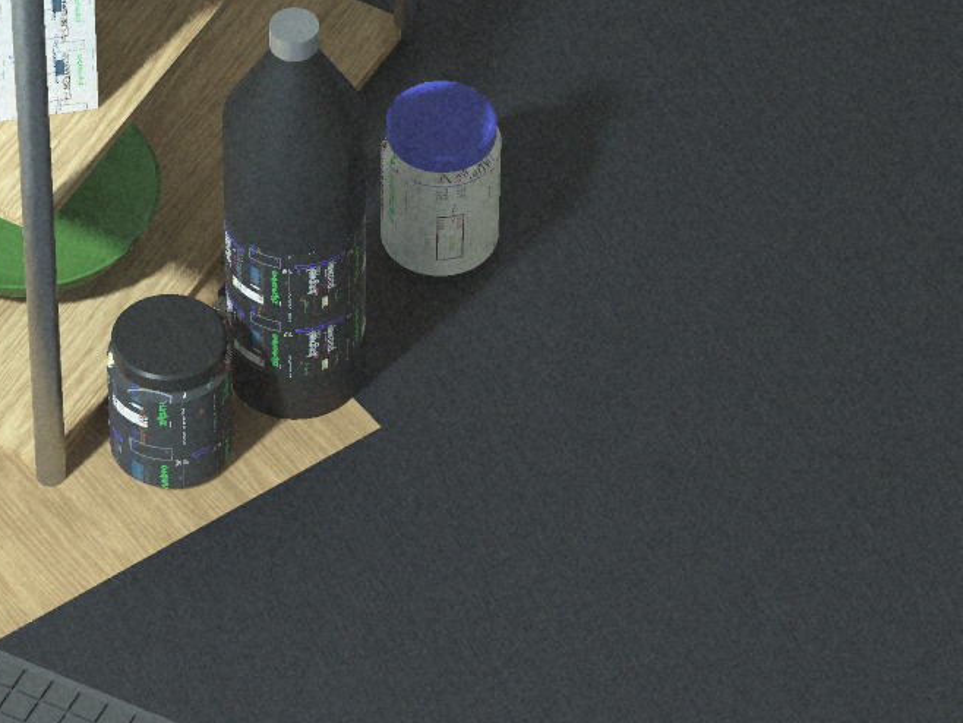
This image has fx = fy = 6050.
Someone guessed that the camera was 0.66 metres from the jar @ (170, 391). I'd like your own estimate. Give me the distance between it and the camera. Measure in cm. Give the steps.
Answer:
True size ≈ 12.2 cm
Endpoints: (169, 294), (169, 486)
Size in the image = 486 - 294 = 192 px
Depth = focal length · true size / size in the image = 6050 · 12.2 / 192 = 384.4 cm
